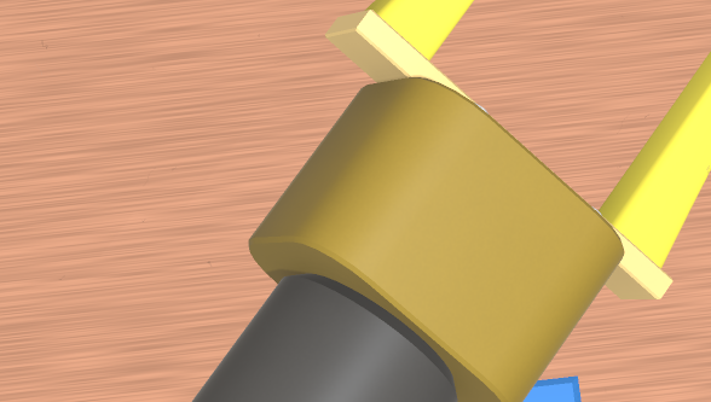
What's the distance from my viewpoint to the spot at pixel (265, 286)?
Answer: Approx. 161.1 centimeters.
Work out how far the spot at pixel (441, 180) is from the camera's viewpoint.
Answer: Approx. 57.1 centimeters.
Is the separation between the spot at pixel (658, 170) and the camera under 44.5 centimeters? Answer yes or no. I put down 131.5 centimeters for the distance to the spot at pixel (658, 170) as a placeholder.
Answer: No.
